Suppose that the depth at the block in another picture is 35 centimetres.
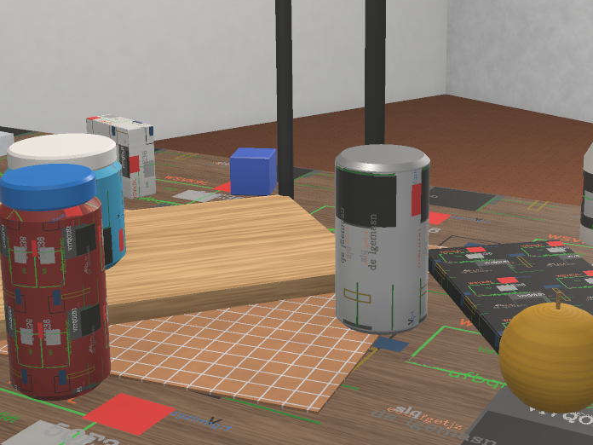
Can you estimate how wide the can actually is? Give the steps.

Distance ~ 68.3 cm
Endpoints: (335, 239), (428, 239)
Span in pixels = 428 - 335 = 93 px
Focal length ~ 990 px
Real span = distance * span in pixels / focal length = 68.3 * 93 / 990 = 6.4 cm
